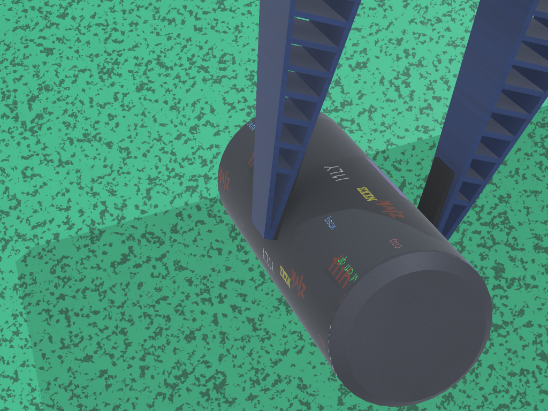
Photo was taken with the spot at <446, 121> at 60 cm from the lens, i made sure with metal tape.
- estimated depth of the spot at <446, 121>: 60 cm.
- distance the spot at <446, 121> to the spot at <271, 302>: 129 cm.
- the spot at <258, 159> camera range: 57 cm.
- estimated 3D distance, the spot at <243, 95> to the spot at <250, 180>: 141 cm.
